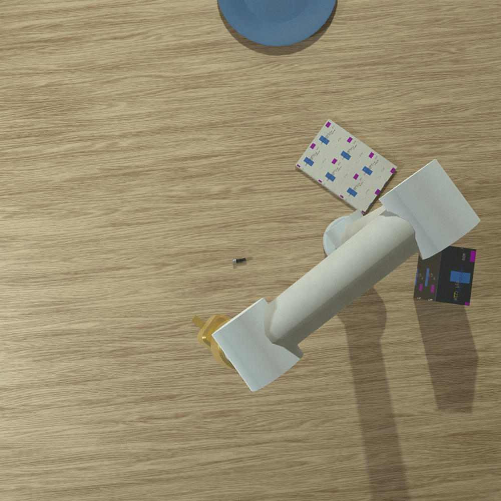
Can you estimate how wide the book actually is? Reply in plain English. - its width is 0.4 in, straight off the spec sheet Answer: It looks closer to 0.4 feet, so I'd double-check that 0.4 in.
